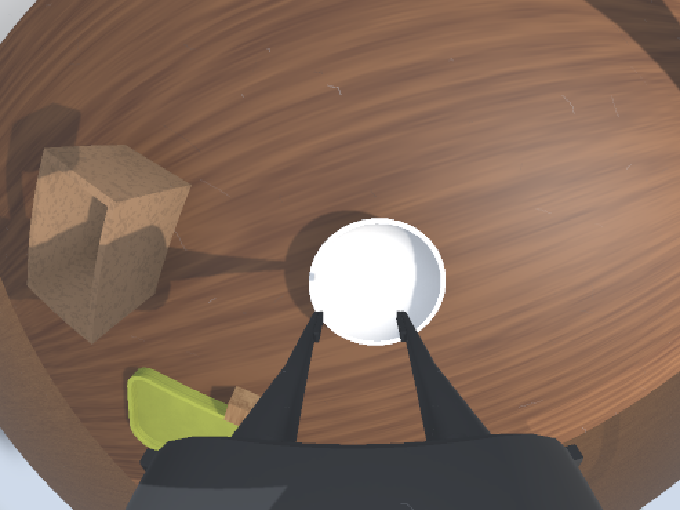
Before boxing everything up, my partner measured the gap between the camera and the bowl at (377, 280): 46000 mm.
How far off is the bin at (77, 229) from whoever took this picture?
Approximately 177 mm
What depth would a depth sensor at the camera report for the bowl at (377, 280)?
I think there's been a mix-up: it looks like 207 mm, not 46000 mm.
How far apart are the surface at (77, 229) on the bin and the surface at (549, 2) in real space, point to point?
Approximately 367 mm
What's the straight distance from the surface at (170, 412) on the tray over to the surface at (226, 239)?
Approximately 190 mm
